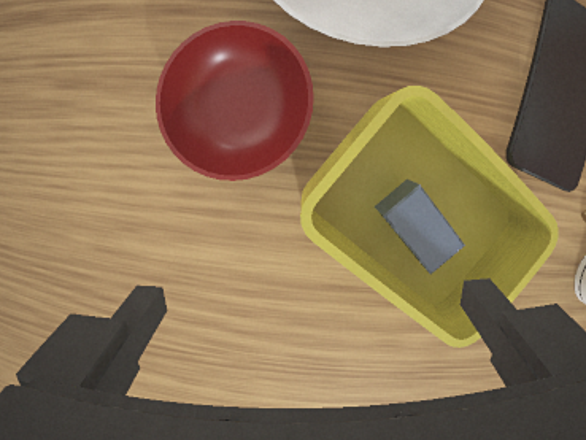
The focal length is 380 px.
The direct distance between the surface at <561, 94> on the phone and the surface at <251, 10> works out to 22.9 cm.
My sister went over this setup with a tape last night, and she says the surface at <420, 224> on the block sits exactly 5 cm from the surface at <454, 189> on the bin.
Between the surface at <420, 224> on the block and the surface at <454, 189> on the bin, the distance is 5 cm.
